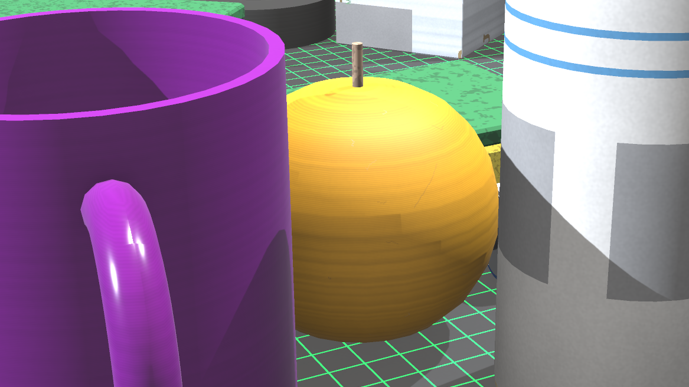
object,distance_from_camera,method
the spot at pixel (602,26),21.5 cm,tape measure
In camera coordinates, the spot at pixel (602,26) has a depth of 21.5 cm.
